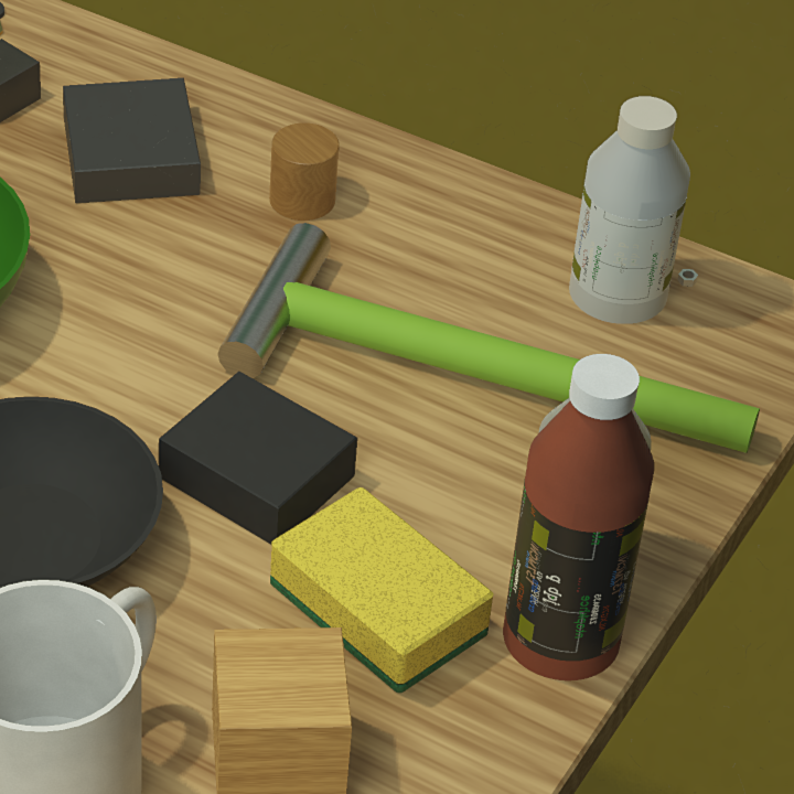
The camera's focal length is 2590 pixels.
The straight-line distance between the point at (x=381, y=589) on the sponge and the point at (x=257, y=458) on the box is 0.11 meters.
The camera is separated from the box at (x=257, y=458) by 1.35 meters.
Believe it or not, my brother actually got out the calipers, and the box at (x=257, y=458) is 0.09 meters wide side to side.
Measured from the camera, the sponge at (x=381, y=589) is 1.33 meters away.
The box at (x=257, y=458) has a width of 0.09 meters.
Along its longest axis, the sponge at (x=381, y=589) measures 0.11 meters.
